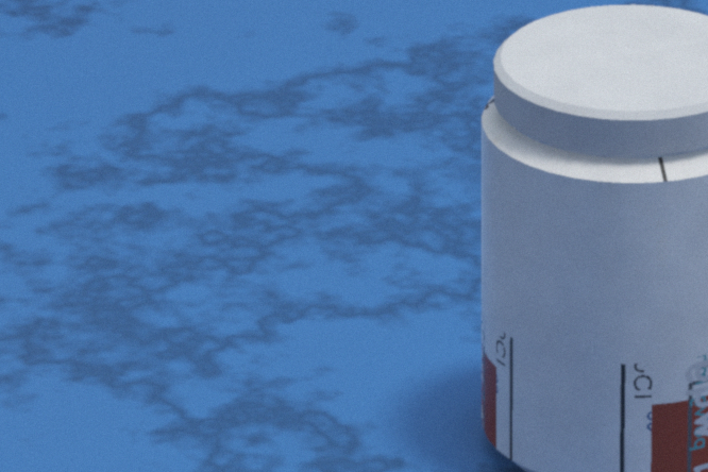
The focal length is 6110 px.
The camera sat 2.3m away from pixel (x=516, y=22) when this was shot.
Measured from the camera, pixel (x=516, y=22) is 2.3m away.
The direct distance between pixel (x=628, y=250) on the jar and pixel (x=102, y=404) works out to 0.21m.
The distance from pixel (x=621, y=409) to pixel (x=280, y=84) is 0.35m.
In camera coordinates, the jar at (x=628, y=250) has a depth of 1.91m.
